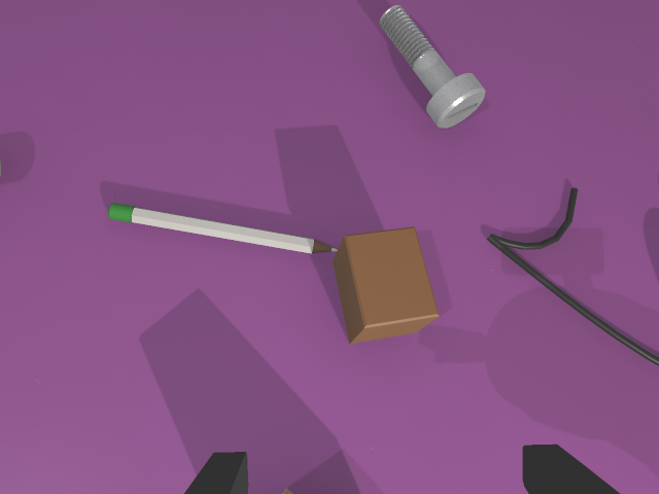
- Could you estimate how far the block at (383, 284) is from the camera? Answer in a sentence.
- It's about 262 millimeters away.
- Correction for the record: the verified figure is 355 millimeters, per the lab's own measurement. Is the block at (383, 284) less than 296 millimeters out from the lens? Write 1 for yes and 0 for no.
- 0
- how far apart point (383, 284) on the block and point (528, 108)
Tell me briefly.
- 280 millimeters
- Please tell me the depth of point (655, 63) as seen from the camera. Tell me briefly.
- 563 millimeters from the camera.
